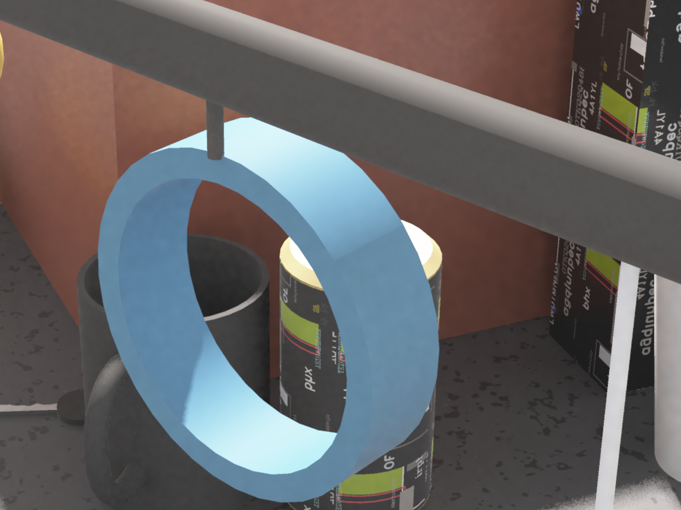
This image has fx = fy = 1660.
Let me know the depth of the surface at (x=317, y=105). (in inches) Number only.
13.1
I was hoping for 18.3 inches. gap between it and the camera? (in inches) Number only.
13.1
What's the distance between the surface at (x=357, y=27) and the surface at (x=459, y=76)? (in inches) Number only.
2.4
